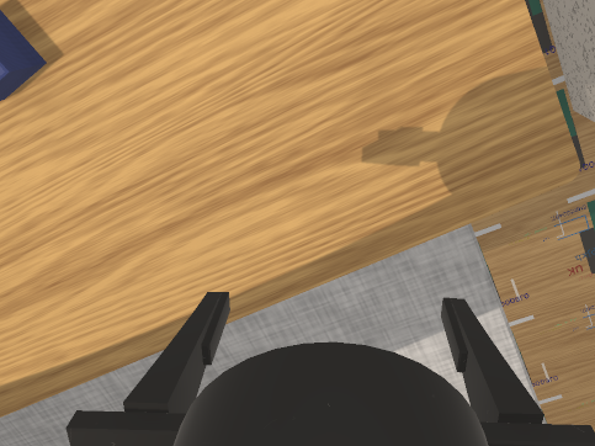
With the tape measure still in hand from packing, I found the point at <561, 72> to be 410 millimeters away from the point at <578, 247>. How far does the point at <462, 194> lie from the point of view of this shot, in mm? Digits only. 281
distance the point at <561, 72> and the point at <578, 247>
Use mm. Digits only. 410
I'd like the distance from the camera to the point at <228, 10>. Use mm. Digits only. 254
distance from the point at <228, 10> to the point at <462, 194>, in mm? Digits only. 157
